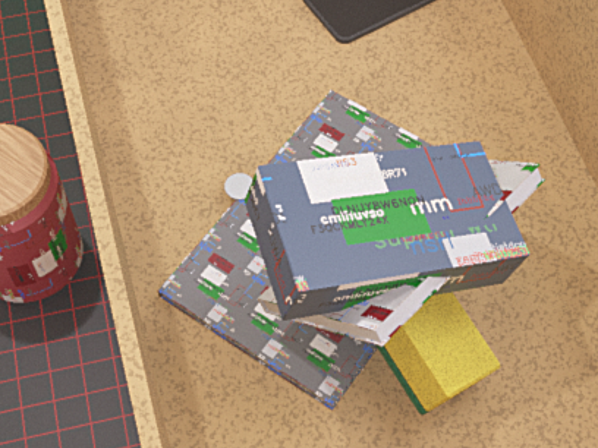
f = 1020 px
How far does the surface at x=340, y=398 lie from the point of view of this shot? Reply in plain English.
Around 731 mm.
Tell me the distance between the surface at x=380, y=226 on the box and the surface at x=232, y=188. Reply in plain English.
It comes to 197 mm.
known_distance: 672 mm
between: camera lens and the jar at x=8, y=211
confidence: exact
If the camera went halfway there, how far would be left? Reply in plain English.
That would be 336 mm.
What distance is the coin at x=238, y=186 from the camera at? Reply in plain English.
It's 810 mm away.
